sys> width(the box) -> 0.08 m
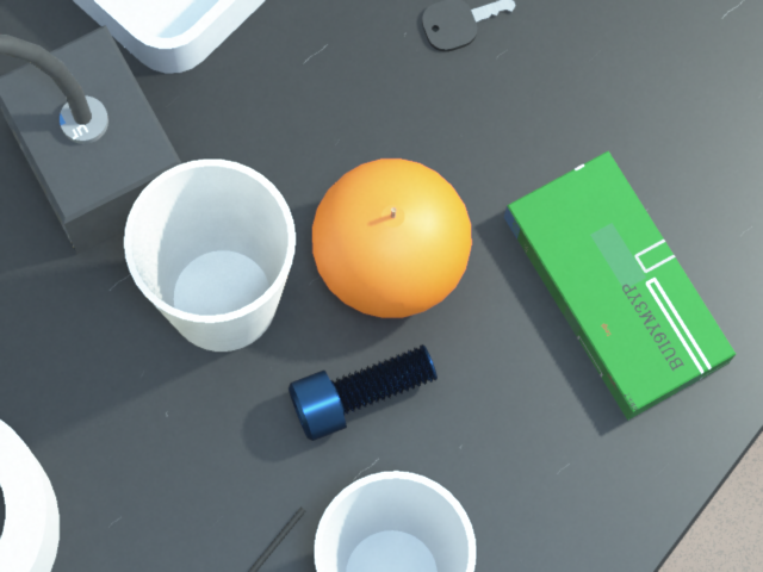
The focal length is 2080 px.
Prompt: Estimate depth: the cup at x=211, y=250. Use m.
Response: 1.36

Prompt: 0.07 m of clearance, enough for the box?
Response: No.

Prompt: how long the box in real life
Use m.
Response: 0.16

